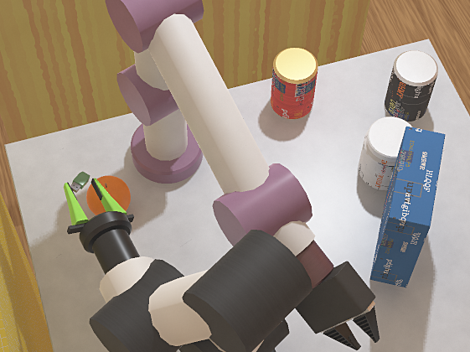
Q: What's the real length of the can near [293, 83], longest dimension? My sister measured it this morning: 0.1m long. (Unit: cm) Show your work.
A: Real span ~ 10.0 cm (from the question)
So the length is 10.0 cm.
